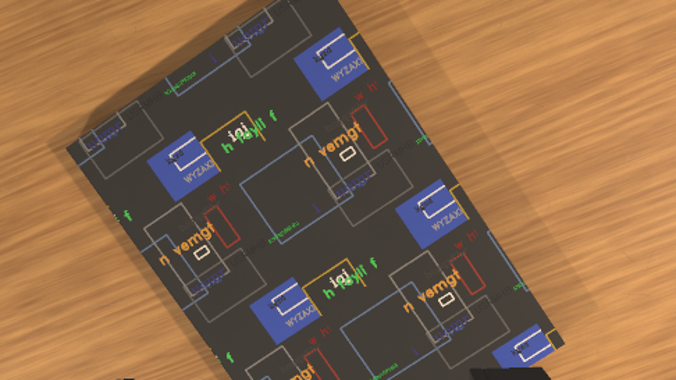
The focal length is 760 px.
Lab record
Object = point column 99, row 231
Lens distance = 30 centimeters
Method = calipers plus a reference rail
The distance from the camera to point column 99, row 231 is 30 centimeters.
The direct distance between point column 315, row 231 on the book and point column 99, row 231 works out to 8.6 centimeters.
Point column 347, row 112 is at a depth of 28.3 centimeters.
